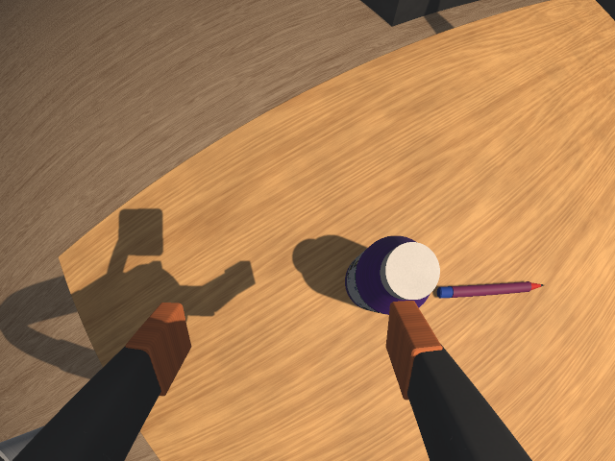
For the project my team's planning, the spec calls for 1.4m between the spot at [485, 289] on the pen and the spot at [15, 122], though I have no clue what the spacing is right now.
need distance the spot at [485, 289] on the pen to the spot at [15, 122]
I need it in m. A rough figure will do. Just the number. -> 1.9
